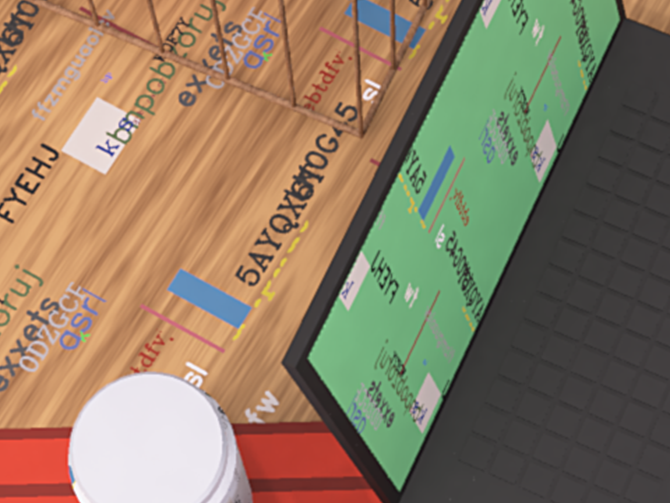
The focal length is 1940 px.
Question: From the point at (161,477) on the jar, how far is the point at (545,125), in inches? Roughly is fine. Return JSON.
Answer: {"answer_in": 13}

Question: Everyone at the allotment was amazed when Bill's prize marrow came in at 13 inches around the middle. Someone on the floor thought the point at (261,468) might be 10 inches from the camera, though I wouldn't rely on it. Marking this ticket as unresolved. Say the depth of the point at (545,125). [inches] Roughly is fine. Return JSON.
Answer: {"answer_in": 45}

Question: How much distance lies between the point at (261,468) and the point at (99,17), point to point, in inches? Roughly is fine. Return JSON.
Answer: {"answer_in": 12}

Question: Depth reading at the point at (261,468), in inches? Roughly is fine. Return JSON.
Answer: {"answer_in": 44}

